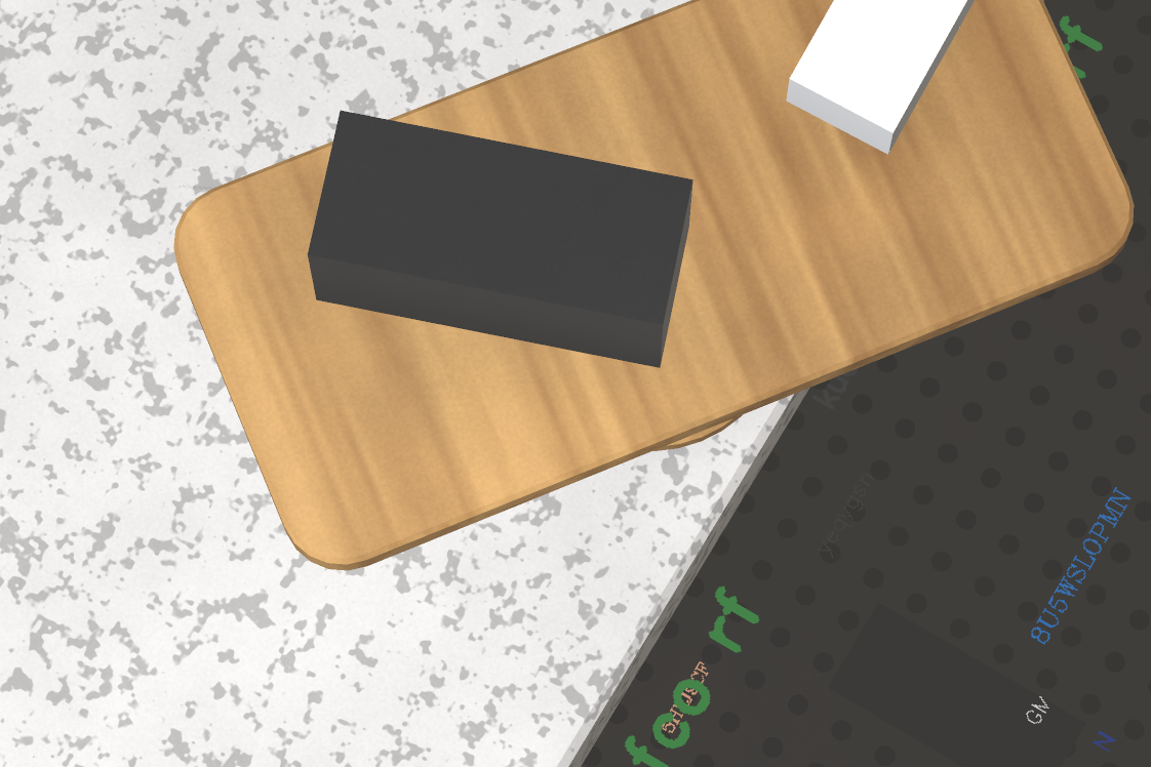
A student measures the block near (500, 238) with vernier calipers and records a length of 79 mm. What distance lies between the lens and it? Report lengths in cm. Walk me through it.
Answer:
Real size = 7.9 cm, as given
Edges: (319, 203), (678, 274)
Size in pixels = sqrt((678 - 319)^2 + (274 - 203)^2) = 366 px
Focal length ≈ 4930 px
Distance = focal length * real size / size in pixels = 4930 * 7.9 / 366 = 106.4 cm
